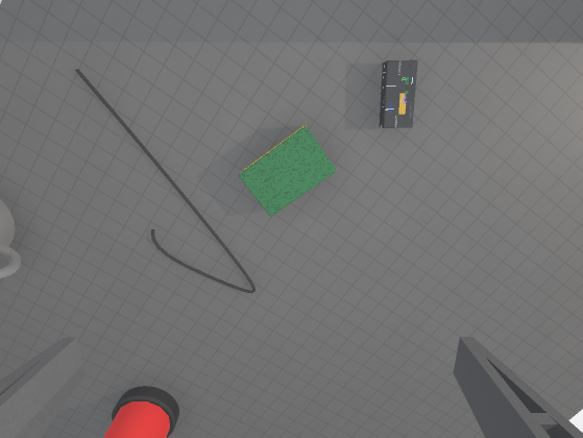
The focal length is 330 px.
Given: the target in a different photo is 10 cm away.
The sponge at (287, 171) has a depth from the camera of 36.1 cm.
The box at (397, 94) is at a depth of 33.9 cm.
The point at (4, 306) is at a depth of 44.7 cm.
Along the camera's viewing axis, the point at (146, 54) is 35.1 cm out.
